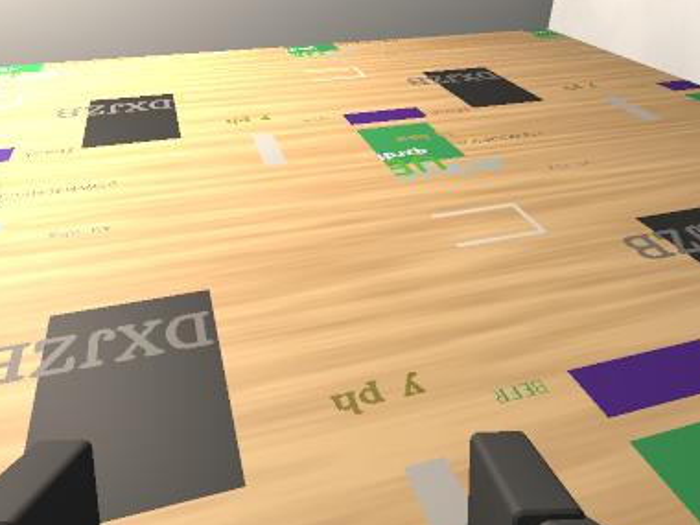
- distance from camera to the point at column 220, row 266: 0.19 m
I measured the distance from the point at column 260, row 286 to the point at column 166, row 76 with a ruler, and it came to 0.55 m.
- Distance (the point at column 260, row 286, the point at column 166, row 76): 0.55 m
